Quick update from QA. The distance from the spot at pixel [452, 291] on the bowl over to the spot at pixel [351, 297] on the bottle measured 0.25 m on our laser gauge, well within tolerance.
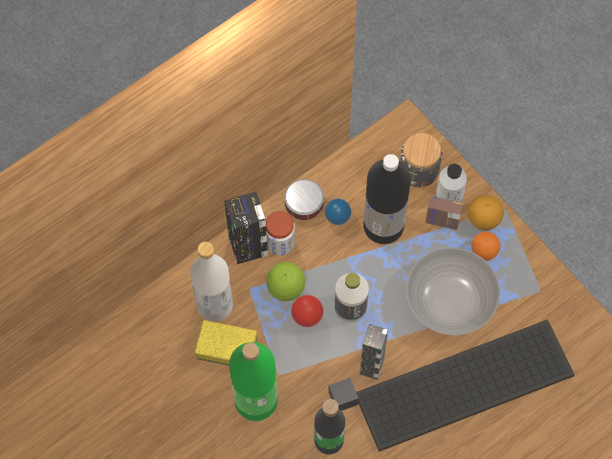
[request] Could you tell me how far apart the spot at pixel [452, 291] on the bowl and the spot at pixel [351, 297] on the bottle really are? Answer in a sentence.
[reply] In the real scene, the spot at pixel [452, 291] on the bowl and the spot at pixel [351, 297] on the bottle are separated by 0.25 m, point to point.
